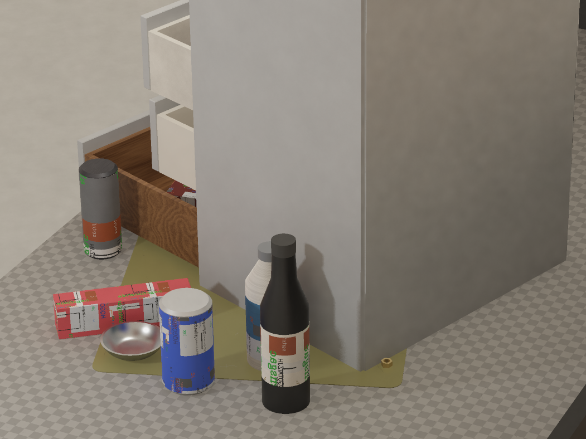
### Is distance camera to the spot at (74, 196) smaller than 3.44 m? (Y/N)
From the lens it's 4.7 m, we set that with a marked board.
N

